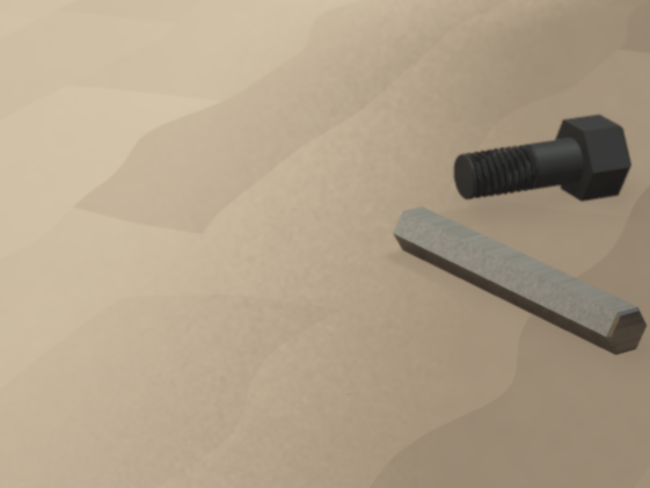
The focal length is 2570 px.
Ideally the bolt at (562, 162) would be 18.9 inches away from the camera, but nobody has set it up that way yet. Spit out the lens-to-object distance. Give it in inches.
The bolt at (562, 162) sits about 16.9 inches away.
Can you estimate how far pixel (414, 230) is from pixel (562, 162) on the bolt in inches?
Close to 1.4 inches.
